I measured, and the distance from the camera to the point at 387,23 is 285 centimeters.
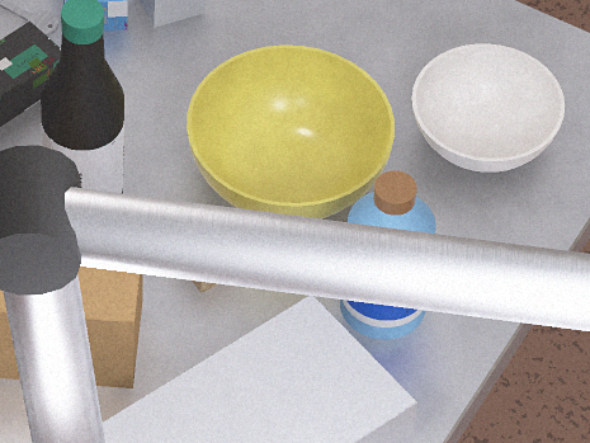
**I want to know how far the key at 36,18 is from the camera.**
approx. 283 centimeters

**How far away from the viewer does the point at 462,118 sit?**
approx. 279 centimeters

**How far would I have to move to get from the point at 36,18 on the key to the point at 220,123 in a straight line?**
approx. 19 centimeters

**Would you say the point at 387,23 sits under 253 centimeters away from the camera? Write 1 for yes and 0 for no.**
0

